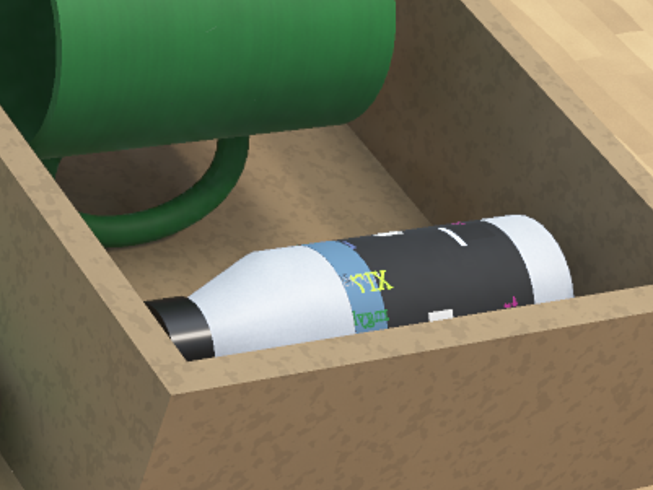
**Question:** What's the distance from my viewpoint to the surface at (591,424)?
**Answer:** about 0.83 metres

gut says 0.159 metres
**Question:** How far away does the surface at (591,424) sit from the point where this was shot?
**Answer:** about 0.83 metres

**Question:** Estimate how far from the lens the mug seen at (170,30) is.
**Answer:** about 0.814 metres

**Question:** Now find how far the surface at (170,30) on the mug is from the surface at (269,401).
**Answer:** about 0.127 metres

